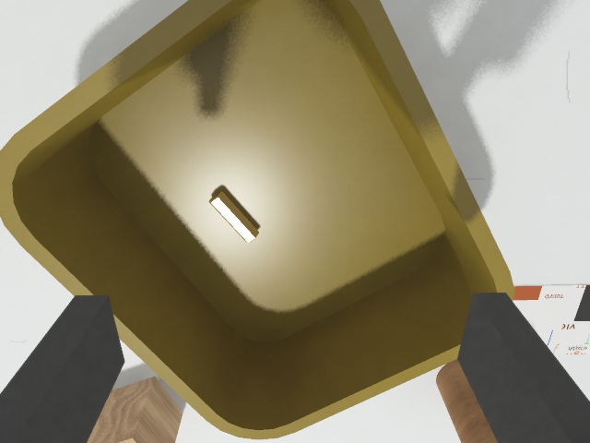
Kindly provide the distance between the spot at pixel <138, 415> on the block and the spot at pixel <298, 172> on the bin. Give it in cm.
17.2 cm.
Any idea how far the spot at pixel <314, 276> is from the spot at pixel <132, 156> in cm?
11.7 cm.
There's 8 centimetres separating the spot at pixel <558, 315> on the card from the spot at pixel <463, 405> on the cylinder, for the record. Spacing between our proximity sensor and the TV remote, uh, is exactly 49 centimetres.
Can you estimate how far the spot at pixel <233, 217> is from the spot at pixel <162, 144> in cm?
4.8 cm.
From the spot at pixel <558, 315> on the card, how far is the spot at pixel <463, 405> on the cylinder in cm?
8 cm.
